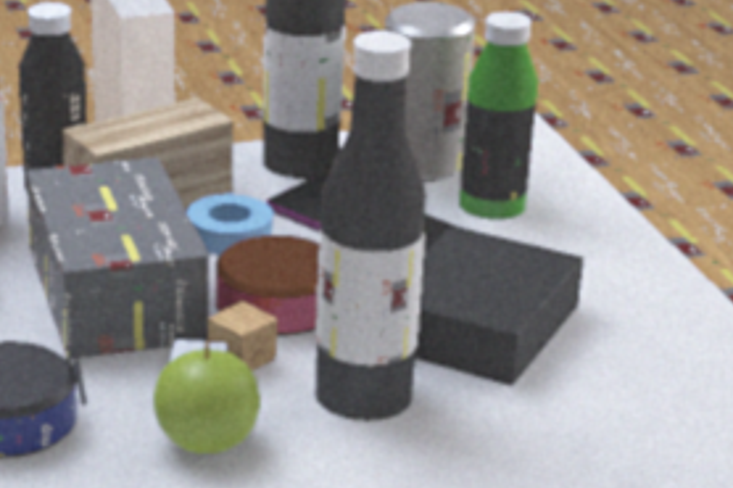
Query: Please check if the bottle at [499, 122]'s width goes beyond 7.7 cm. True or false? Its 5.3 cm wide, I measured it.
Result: false
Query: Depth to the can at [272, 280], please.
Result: 135.5 cm
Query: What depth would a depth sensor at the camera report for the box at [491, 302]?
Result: 131.2 cm
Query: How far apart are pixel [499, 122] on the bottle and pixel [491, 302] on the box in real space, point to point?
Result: 22.6 cm
